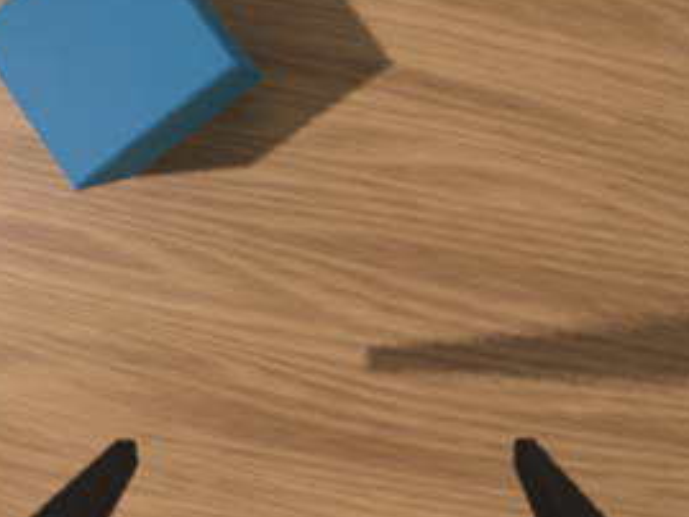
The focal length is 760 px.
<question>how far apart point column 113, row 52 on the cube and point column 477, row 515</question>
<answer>~16.2 cm</answer>
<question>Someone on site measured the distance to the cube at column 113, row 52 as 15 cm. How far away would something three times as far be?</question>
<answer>45 cm</answer>
